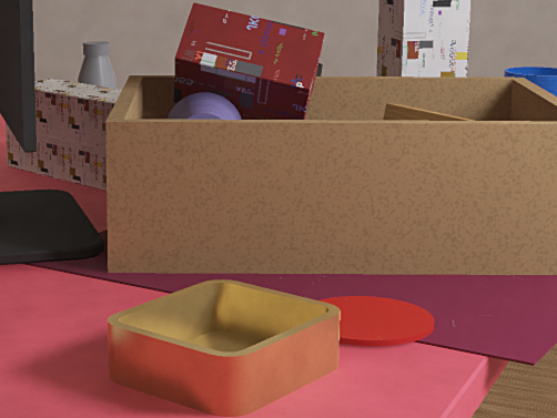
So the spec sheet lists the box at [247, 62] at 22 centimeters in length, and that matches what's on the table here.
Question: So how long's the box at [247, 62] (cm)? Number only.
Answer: 22

